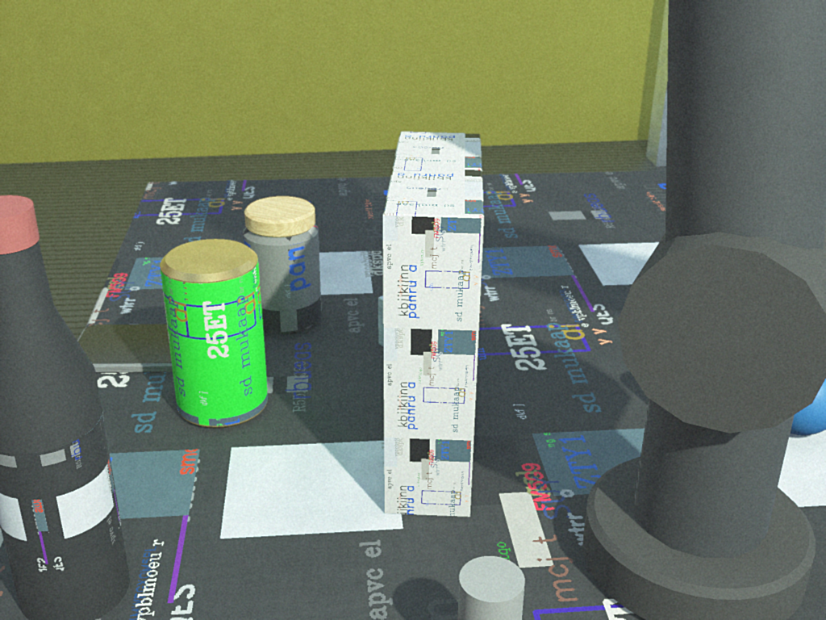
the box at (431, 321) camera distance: 543 mm
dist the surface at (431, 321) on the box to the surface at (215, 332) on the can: 179 mm
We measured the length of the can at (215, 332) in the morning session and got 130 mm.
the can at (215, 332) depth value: 636 mm
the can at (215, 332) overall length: 130 mm
